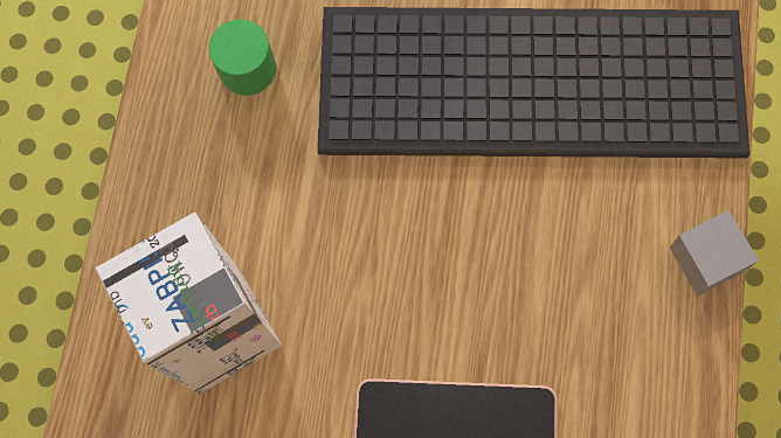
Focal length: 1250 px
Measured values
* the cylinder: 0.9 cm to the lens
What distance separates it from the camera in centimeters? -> That 0.9 cm doesn't fit this picture. I'd estimate 101.9 cm.
